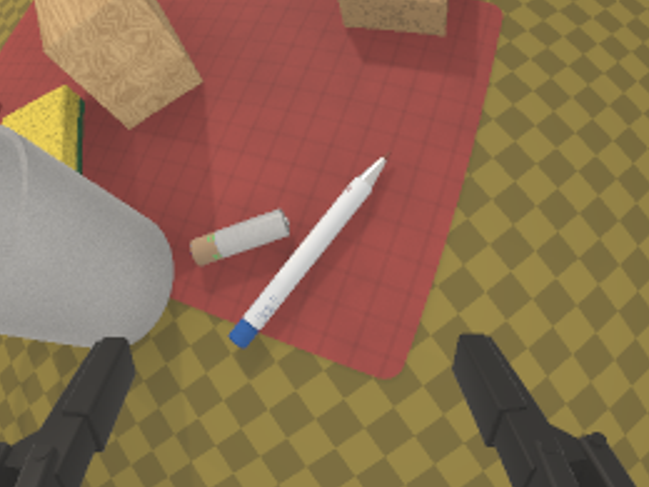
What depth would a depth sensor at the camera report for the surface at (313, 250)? The surface at (313, 250) is at a depth of 22.3 centimeters.
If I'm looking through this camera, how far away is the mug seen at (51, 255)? Along the camera's viewing axis, the mug seen at (51, 255) is 14.9 centimeters out.
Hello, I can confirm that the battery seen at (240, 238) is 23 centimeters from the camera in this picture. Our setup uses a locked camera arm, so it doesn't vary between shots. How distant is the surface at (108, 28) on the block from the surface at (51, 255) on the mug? Taking depth into account, the surface at (51, 255) on the mug and the surface at (108, 28) on the block are 13.1 centimeters apart.
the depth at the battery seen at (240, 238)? Measured from the camera, the battery seen at (240, 238) is 23 centimeters away.
